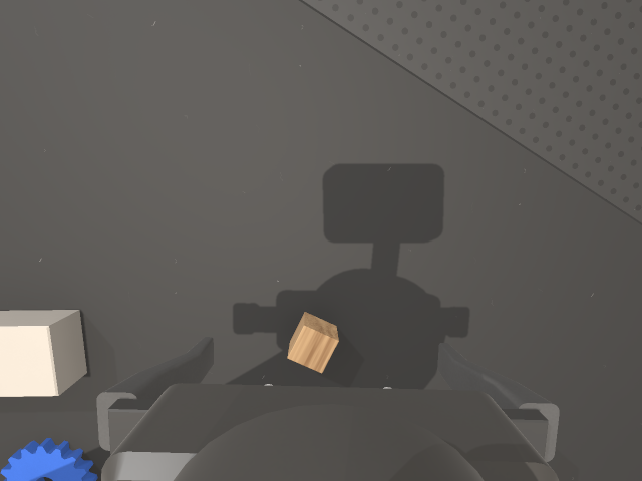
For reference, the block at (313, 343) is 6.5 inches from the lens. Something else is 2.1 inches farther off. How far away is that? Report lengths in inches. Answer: 8.6
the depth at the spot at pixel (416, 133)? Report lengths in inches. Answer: 6.7
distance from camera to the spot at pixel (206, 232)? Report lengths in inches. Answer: 6.9
